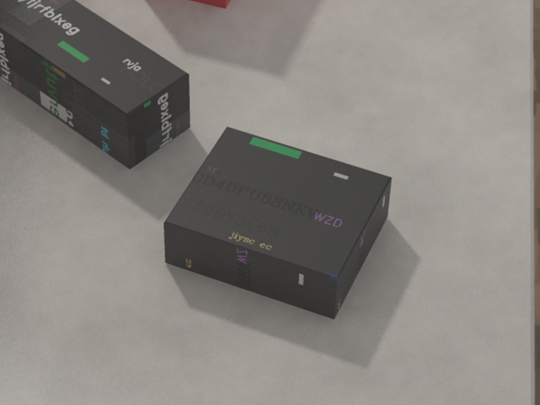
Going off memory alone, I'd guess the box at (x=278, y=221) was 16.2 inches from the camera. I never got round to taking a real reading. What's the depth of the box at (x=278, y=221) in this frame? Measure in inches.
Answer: 28.4 inches
